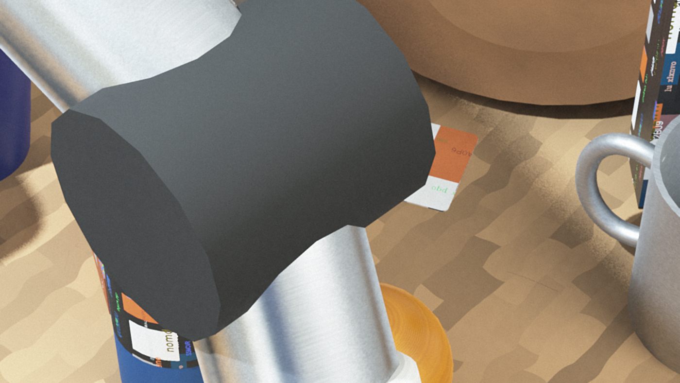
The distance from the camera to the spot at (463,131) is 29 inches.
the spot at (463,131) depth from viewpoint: 29 inches.
